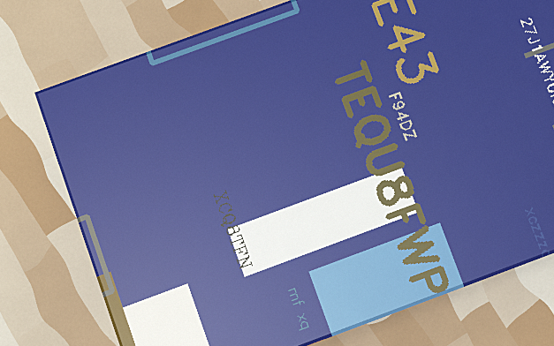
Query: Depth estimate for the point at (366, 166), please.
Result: Depth: 10.5 inches.
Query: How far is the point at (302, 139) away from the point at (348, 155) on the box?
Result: Approximately 0.4 inches.
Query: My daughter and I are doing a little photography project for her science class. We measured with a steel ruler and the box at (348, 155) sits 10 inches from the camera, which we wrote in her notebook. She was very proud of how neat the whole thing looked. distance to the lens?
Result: The camera is 10 inches from the box at (348, 155).
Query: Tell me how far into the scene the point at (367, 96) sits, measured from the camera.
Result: Depth: 10 inches.
